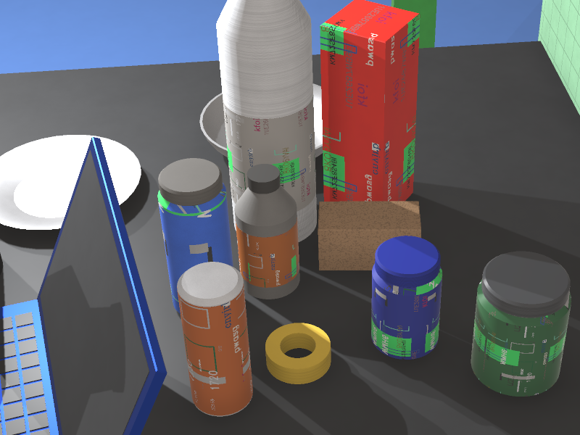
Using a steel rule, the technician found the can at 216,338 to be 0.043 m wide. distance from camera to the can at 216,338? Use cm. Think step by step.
Actual size = 4.3 cm, as given
Endpoints: (184, 342), (247, 335)
Apparent size = sqrt((247 - 184)^2 + (342 - 335)^2) = 63 px
Focal length: about 1040 px
Distance = focal length * actual size / apparent size = 1040 * 4.3 / 63 = 71.0 cm
